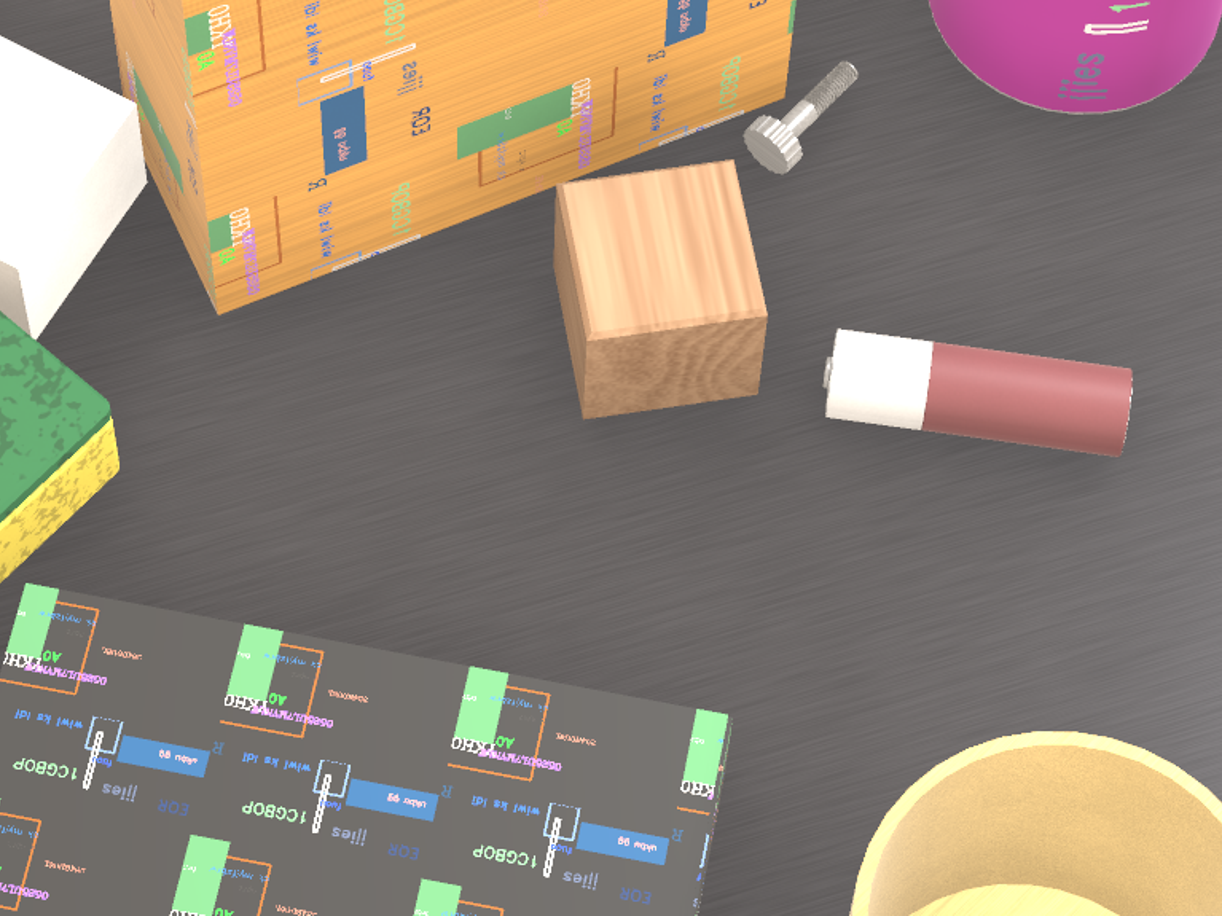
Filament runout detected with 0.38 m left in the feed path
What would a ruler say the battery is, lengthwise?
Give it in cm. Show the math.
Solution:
Distance ≈ 98.6 cm
Opposite edges: (826, 372), (1129, 413)
Size in pixels = sqrt((1129 - 826)^2 + (413 - 372)^2) = 306 px
Focal length ≈ 4240 px
Actual size = distance * size in pixels / focal length = 98.6 * 306 / 4240 = 7.1 cm
